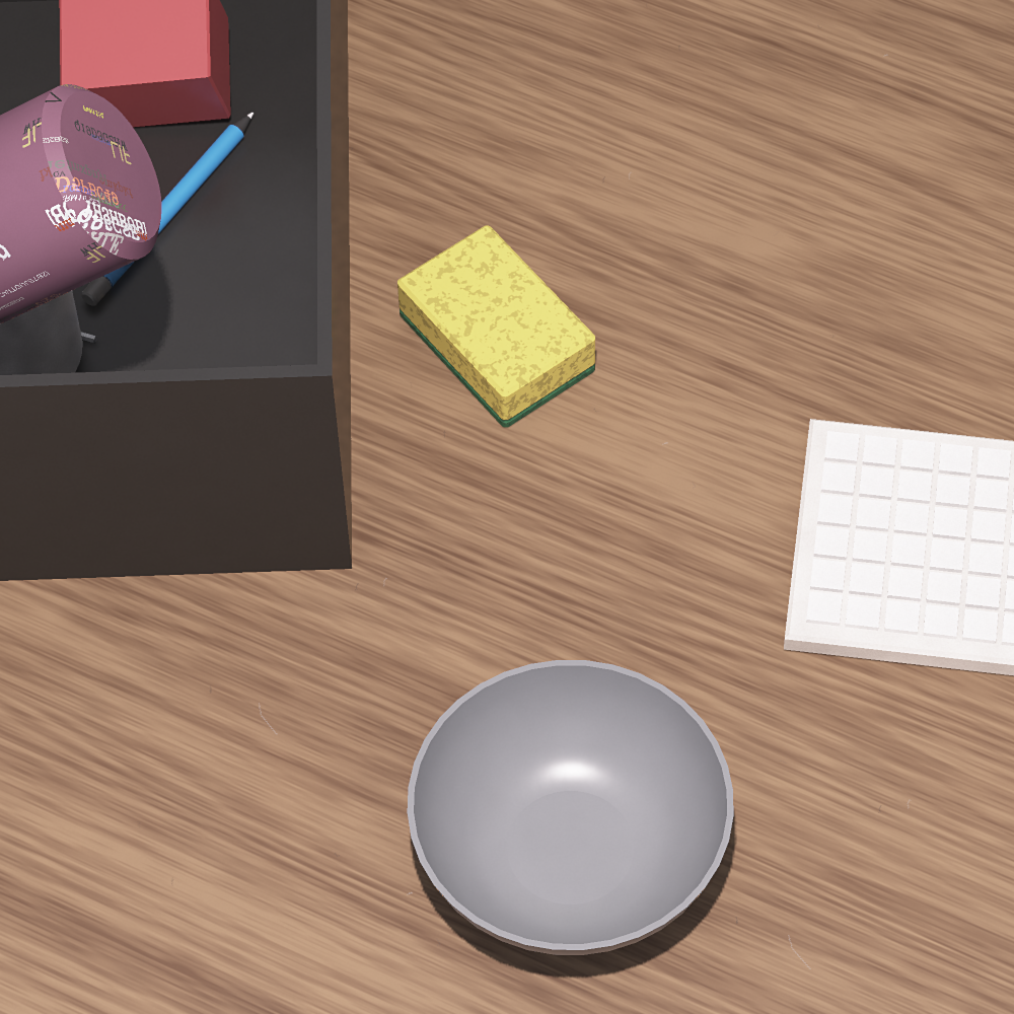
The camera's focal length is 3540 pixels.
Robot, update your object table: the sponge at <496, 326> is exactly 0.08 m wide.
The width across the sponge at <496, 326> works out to 0.08 m.
